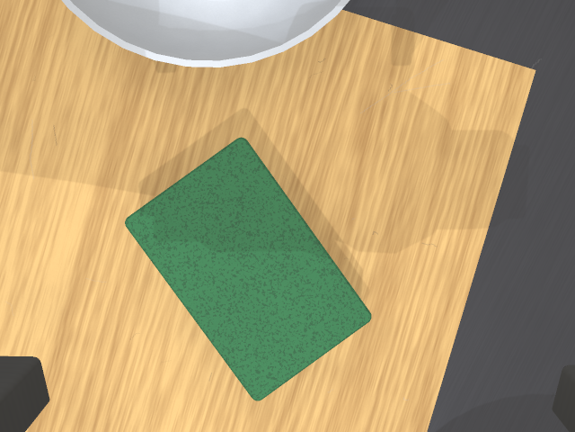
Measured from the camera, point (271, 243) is 0.192 meters away.
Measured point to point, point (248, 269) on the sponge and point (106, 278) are 0.085 meters apart.
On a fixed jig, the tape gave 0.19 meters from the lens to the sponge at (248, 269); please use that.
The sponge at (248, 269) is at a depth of 0.19 meters.
